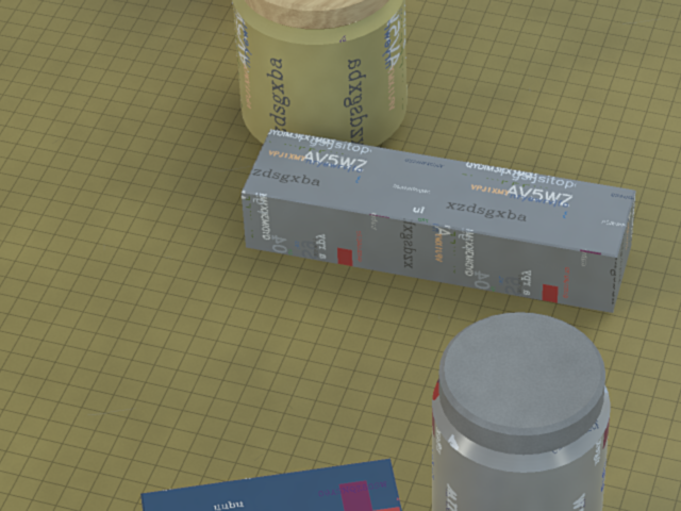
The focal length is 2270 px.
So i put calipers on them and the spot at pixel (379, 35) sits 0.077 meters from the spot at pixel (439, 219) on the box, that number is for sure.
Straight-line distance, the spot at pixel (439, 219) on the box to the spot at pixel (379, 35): 0.077 meters.
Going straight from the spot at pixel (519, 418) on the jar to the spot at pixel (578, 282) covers 0.174 meters.
